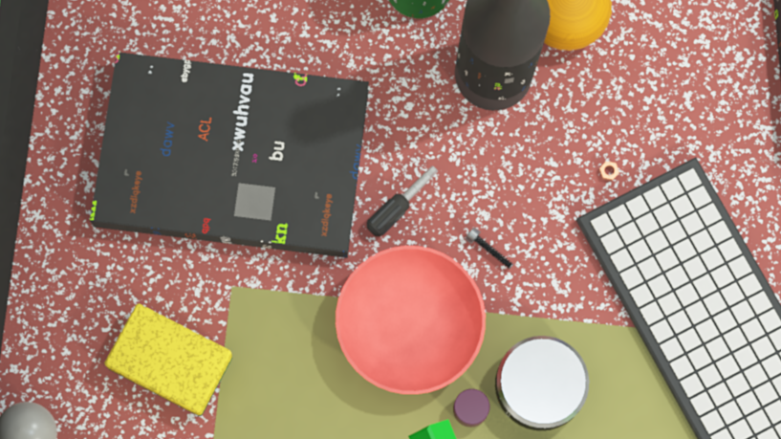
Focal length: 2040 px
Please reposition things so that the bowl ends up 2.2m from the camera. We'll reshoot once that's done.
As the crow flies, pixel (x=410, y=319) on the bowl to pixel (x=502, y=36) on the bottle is 0.3m.
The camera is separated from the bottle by 1.8m.
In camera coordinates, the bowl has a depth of 1.9m.
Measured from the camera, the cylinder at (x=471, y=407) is 1.9m away.
